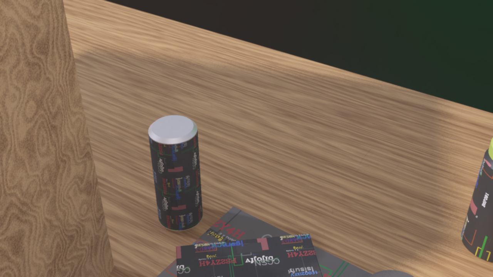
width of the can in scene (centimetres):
5
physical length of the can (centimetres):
14
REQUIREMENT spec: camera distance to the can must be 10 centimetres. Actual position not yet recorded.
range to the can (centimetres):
63
